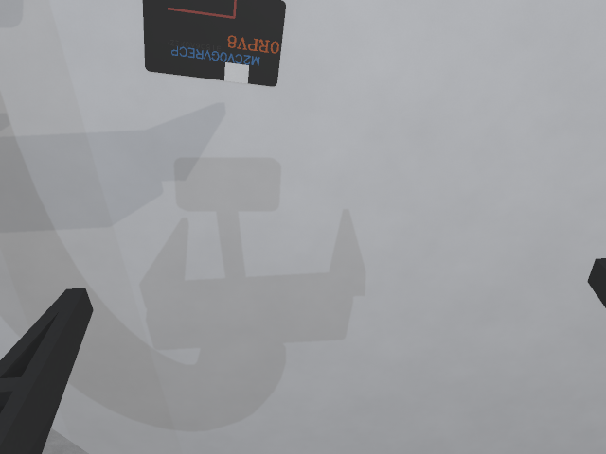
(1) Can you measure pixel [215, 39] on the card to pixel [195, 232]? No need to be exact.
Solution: The distance from pixel [215, 39] on the card to pixel [195, 232] is 0.15 metres.
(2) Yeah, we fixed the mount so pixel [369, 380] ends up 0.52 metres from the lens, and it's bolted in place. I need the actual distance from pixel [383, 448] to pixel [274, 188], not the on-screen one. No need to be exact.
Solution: Measured point to point, pixel [383, 448] and pixel [274, 188] are 0.37 metres apart.
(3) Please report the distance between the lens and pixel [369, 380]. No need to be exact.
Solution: Pixel [369, 380] sits 0.52 metres from the camera.
